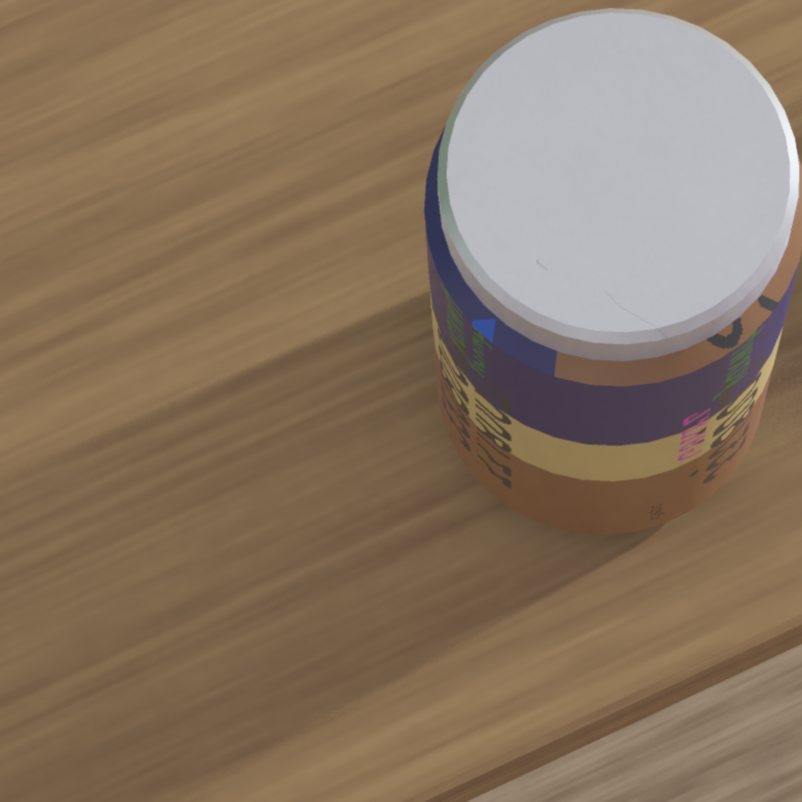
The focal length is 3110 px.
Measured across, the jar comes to 81 millimetres.
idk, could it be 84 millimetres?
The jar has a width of 81 millimetres.
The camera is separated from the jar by 652 millimetres.
